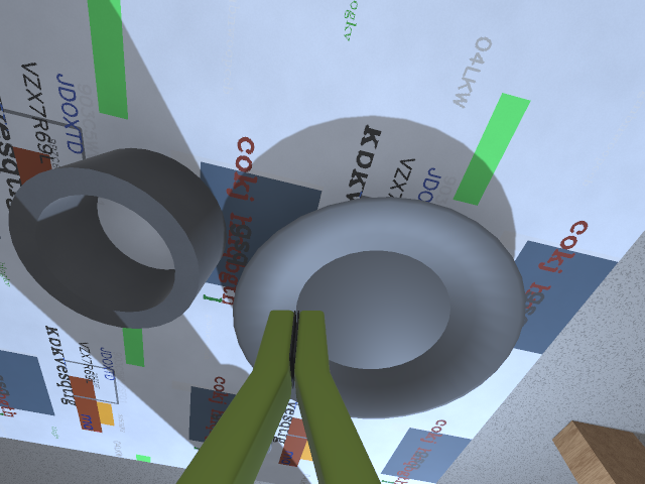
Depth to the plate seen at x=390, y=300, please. 23 cm
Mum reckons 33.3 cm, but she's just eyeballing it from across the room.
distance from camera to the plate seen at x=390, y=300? 23 cm
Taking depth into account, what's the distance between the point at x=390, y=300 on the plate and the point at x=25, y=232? 22.8 cm
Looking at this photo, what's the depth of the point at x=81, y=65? 16.9 cm
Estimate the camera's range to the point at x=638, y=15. 14.8 cm
